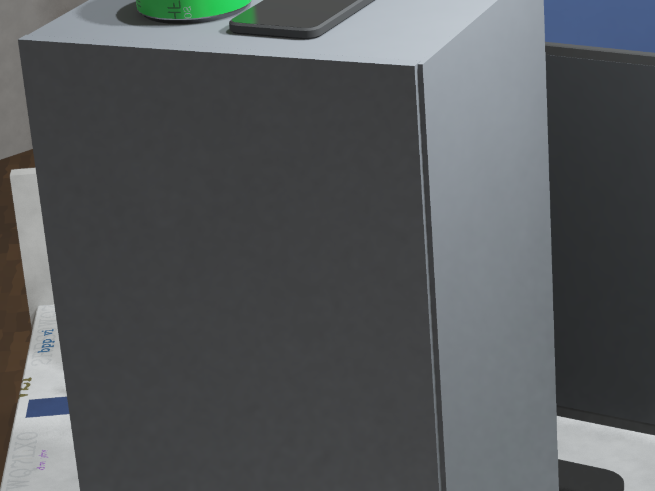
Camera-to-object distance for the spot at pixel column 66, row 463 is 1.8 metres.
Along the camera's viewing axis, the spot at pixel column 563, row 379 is 1.6 metres out.
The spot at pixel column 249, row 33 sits 1.23 metres from the camera.
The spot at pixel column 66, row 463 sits 1.8 metres from the camera.
